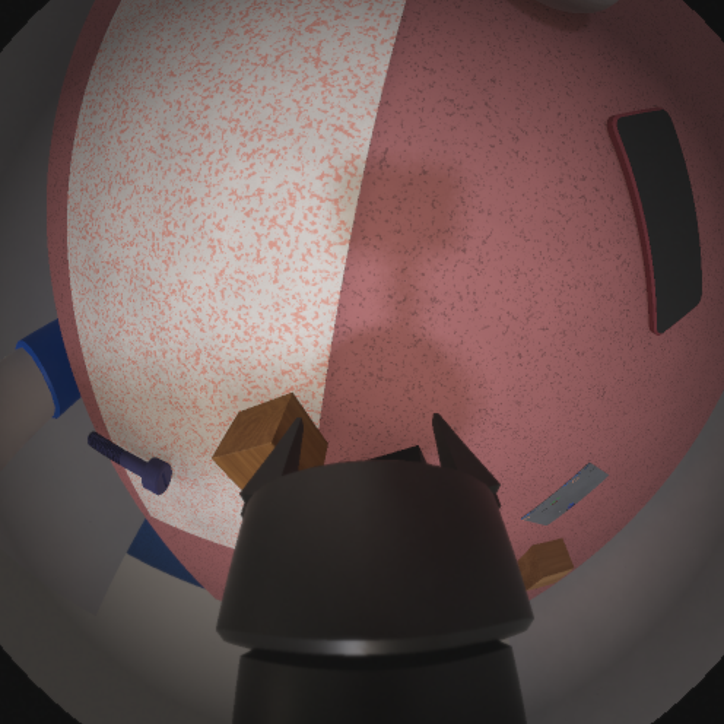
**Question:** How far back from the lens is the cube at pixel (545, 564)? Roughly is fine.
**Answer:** 9 inches

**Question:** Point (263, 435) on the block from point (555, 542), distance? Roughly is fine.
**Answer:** 14 inches

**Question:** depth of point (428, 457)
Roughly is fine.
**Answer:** 7 inches

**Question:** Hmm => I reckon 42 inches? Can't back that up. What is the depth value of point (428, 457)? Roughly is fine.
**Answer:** 7 inches

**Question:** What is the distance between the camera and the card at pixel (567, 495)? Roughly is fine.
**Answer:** 8 inches

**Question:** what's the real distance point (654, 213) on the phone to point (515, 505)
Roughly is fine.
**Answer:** 10 inches

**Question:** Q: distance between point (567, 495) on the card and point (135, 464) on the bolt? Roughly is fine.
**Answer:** 15 inches

